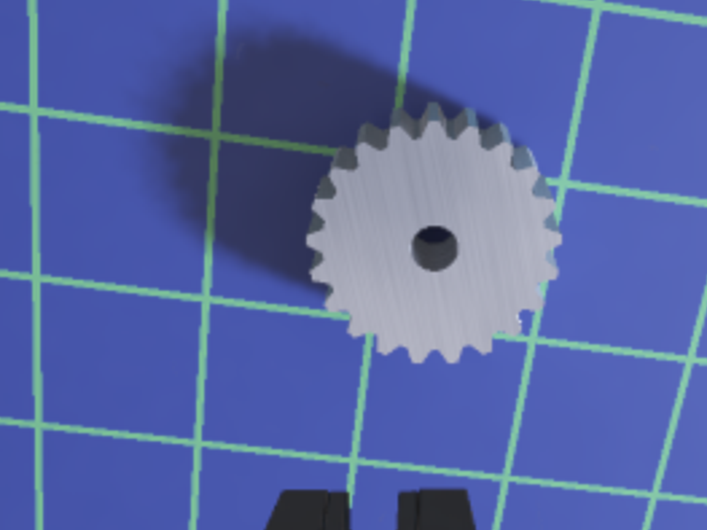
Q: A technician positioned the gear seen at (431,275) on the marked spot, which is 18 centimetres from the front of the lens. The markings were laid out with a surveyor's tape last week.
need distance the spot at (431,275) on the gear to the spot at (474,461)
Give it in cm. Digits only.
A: 5
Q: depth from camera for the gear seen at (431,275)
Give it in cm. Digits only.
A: 18
